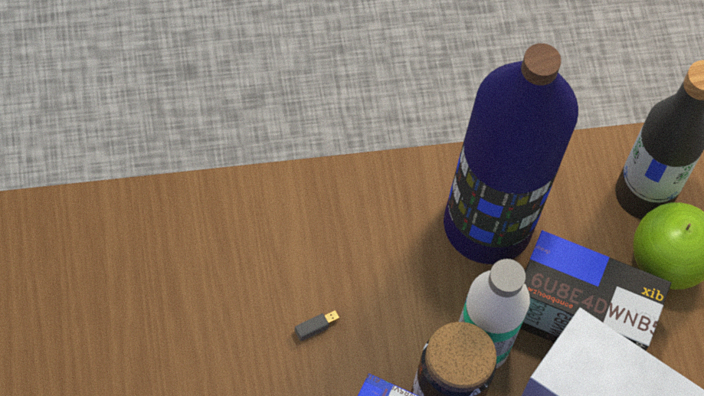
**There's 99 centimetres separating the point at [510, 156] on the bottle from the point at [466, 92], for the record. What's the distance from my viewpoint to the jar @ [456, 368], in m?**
1.39

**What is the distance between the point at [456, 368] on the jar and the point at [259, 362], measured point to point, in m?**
0.21

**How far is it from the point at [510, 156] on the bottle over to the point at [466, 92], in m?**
0.99

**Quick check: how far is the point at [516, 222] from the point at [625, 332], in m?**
0.14

